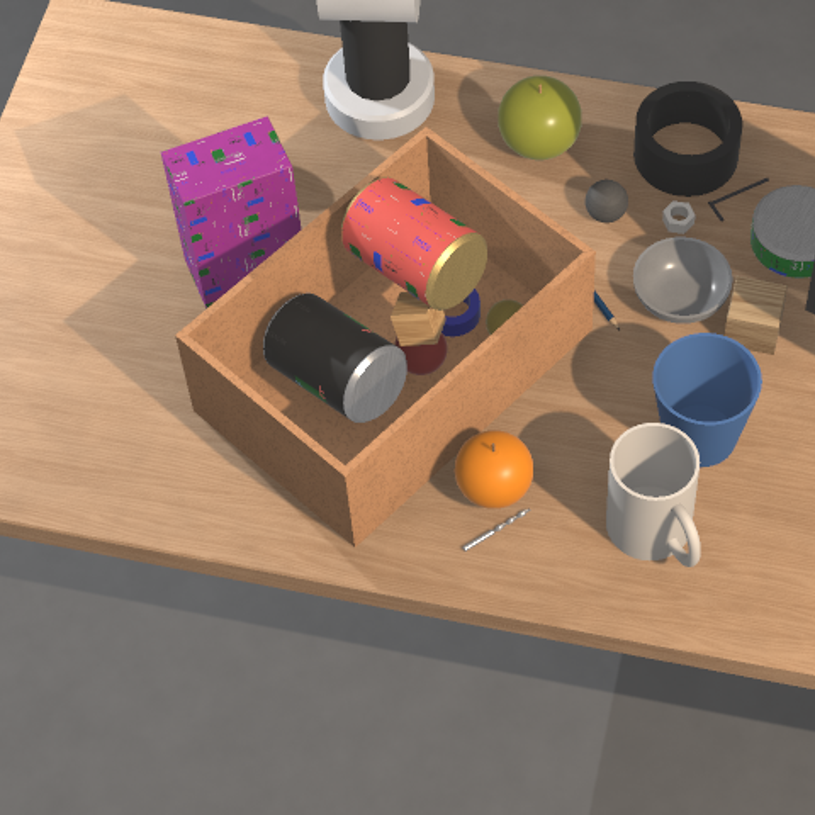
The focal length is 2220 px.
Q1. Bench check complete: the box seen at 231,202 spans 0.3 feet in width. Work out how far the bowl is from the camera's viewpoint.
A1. It's 5.8 feet away.

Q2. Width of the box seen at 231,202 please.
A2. It's 0.3 feet, as stated.

